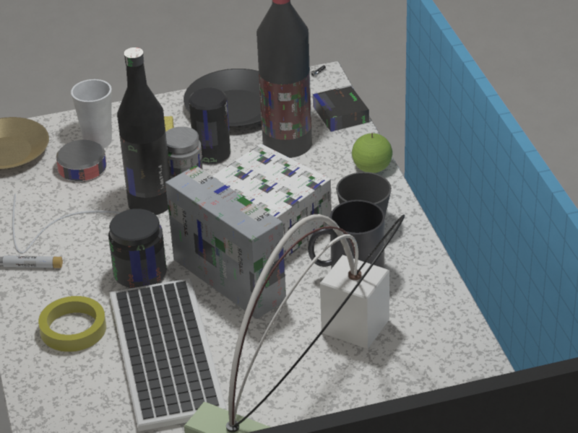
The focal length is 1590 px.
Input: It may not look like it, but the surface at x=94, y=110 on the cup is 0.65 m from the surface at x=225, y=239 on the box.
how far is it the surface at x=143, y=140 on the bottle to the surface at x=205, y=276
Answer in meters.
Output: 0.34 m.
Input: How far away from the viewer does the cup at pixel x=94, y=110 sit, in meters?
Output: 3.8 m.
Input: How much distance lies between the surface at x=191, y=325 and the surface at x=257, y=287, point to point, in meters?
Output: 0.39 m.
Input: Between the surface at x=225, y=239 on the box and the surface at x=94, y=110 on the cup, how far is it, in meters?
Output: 0.65 m.
